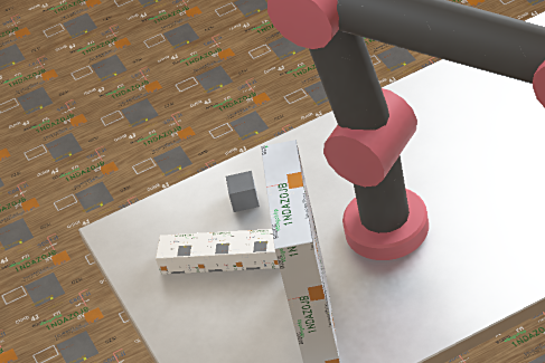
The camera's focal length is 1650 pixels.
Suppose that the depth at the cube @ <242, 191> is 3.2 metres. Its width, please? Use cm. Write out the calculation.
Distance from the camera ≈ 320.0 cm (given)
Edge pixels: (228, 194), (256, 188)
Size in pixels = √((256 − 228)² + (194 − 188)²) = 29 px
Physical size = distance from the camera × size in pixels / focal length = 320.0 × 29 / 1650 = 5.6 cm
